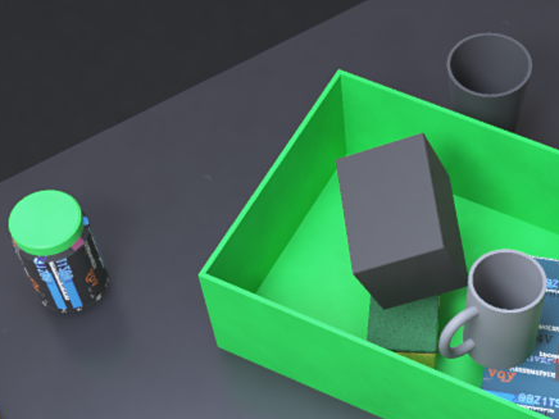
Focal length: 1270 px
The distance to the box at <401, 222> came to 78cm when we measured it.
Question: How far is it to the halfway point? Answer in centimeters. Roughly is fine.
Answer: 39cm.

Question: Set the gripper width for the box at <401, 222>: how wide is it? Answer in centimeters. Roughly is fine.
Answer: 7cm.

